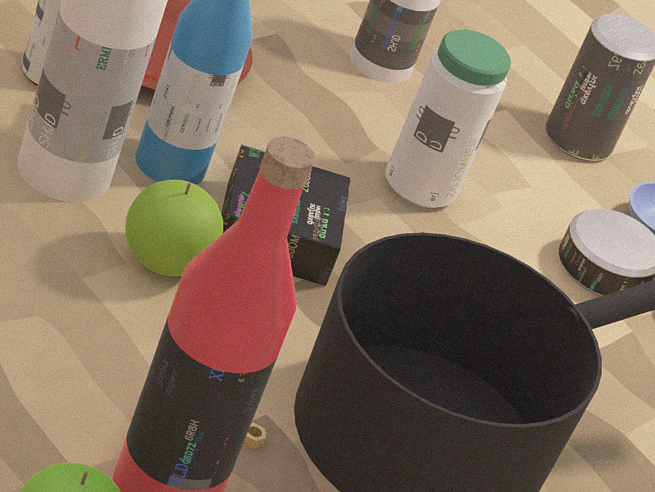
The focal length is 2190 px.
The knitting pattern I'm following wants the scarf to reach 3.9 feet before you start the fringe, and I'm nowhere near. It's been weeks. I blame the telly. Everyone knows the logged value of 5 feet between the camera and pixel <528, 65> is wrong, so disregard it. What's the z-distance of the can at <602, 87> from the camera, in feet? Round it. ~6 feet
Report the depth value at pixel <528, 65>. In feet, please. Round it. ~7 feet
